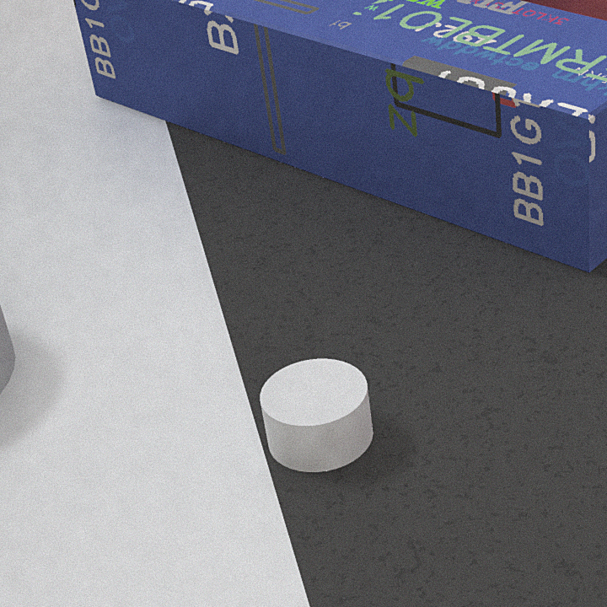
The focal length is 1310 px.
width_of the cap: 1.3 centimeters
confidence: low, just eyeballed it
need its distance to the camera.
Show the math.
Real size ~ 1.9 cm
Edge pixels: (264, 422), (369, 409)
Apparent size = sqrt((369 - 264)**2 + (422 - 409)**2) = 106 px
Depth = focal length * real size / apparent size = 1310 * 1.9 / 106 = 23.5 cm
